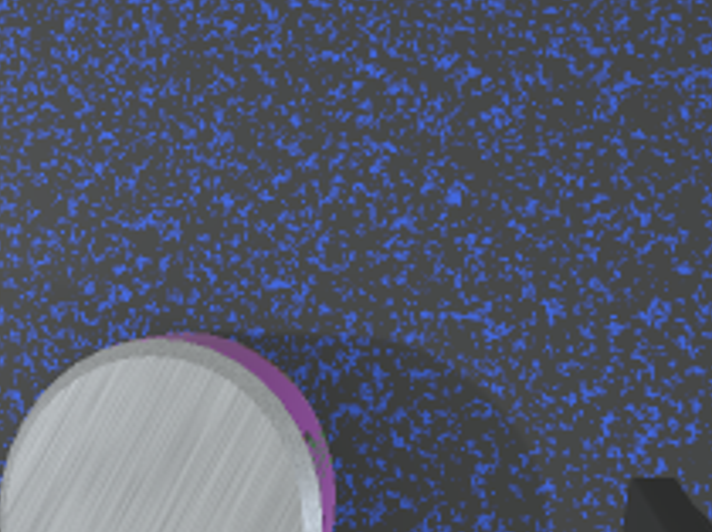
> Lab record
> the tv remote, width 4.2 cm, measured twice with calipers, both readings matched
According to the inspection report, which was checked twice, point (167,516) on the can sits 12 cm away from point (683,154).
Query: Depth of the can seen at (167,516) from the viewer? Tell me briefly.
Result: The camera is 14.6 cm from the can seen at (167,516).
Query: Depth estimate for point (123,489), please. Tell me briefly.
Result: The camera is 14.7 cm from point (123,489).
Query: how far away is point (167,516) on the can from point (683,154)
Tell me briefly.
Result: It's 12 cm.
